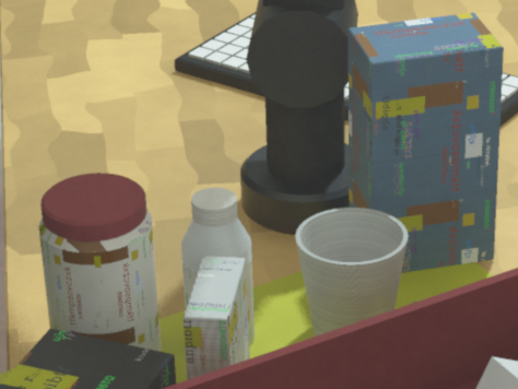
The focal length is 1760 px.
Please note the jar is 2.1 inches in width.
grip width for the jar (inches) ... 2.1
